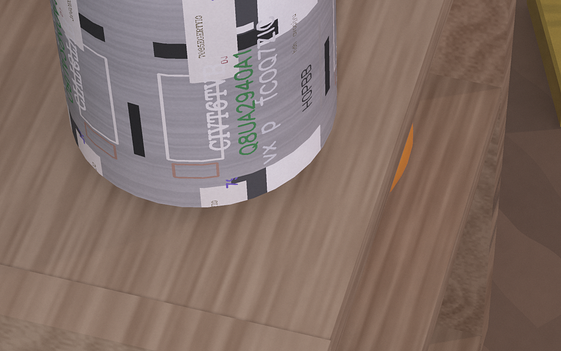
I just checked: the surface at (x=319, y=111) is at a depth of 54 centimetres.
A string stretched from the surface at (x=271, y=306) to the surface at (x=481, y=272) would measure 36 centimetres.
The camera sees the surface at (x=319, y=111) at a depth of 54 centimetres.
